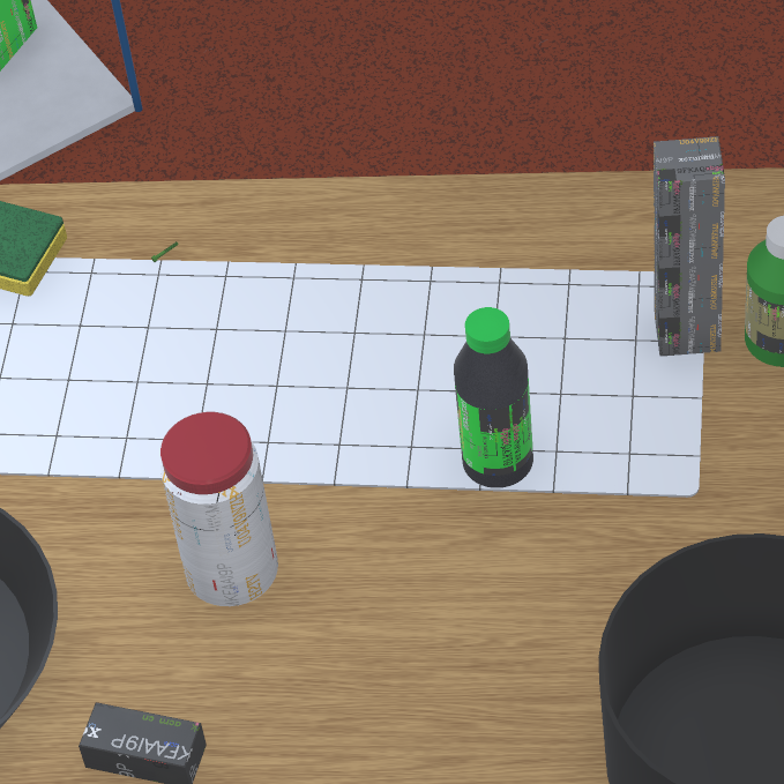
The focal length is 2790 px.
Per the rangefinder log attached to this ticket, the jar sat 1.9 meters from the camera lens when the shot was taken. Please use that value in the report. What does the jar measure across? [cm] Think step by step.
Depth = 190.0 cm, as given
Endpoints: (173, 520), (266, 497)
Size in the image = √((266 - 173)² + (520 - 497)²) = 96 px
Physical size = depth × size in the image / focal length = 190.0 × 96 / 2790 = 6.5 cm
